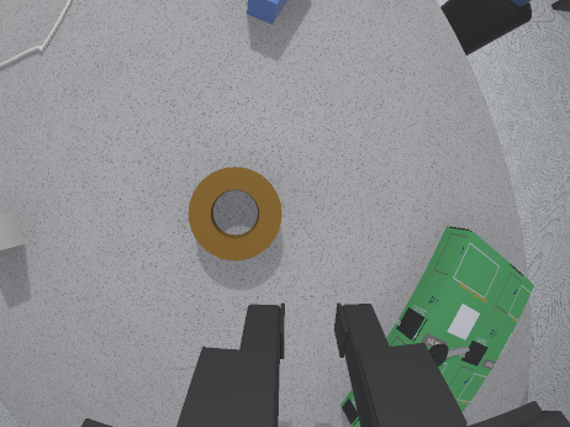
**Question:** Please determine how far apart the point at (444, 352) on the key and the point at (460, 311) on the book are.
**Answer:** 0.037 metres.

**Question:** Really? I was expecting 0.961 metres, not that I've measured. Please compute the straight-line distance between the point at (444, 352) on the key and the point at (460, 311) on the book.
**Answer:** 0.037 metres.

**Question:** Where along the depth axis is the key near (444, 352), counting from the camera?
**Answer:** 0.206 metres.

